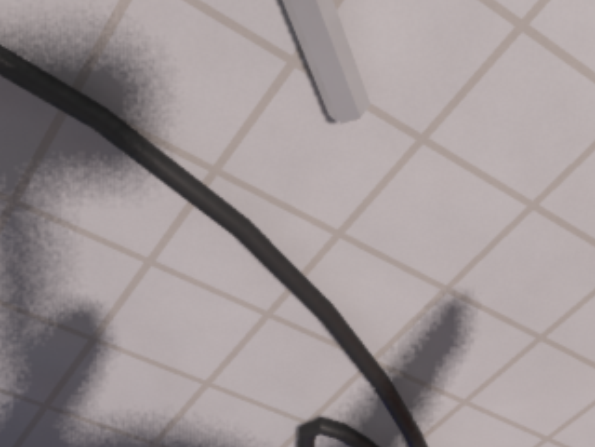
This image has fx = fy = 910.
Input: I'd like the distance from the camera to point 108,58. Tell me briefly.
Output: Roughly 200 millimetres.
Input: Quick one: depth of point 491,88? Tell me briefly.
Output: Estimated at 200 millimetres.
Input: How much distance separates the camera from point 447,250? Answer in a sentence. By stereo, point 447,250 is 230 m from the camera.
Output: About 230 millimetres, going by the photo. Is 230 m a typo?
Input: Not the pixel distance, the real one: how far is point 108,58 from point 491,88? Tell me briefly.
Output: roughly 81 millimetres
